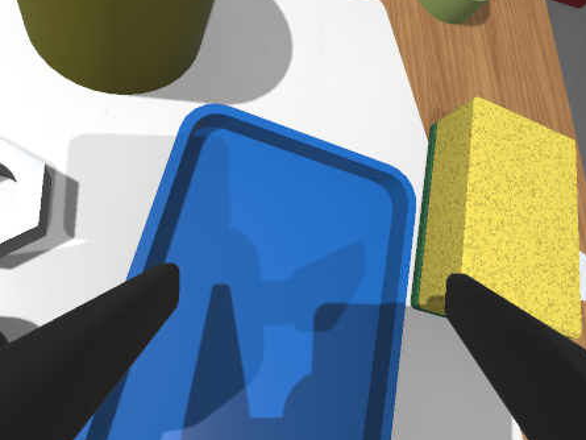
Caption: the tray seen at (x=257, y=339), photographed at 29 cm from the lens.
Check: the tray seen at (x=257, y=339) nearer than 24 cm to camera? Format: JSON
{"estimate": false}
